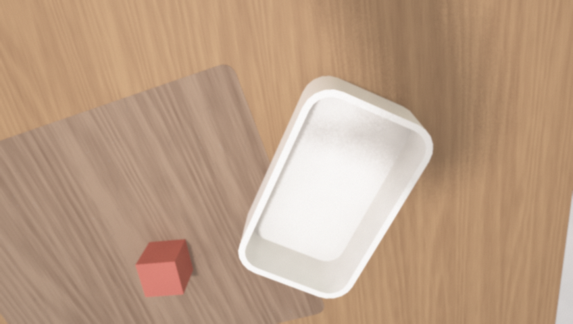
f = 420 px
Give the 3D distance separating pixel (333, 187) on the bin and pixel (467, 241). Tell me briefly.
I'd say 18.1 centimetres.
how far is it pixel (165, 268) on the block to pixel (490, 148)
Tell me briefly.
About 39.4 centimetres apart.
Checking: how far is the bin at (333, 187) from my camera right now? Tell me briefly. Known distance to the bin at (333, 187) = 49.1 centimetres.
49.1 centimetres from the camera.
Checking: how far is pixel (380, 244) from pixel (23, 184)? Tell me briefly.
Straight line: 44 centimetres.
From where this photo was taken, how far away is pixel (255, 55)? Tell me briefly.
44 centimetres from the camera.
